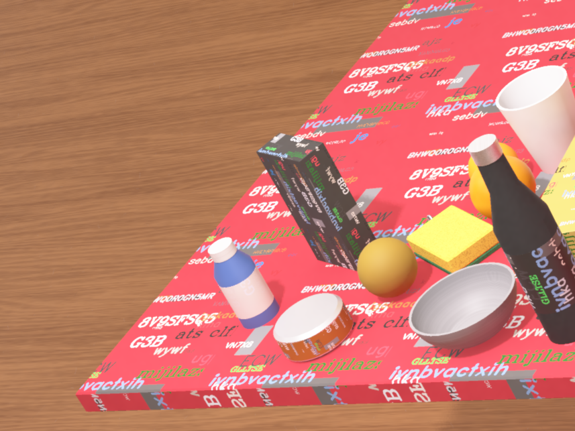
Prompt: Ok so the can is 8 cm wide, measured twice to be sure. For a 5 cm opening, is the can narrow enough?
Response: no

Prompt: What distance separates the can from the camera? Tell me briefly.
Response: Depth: 257 cm.

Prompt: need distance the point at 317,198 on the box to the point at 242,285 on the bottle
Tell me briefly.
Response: 13 cm

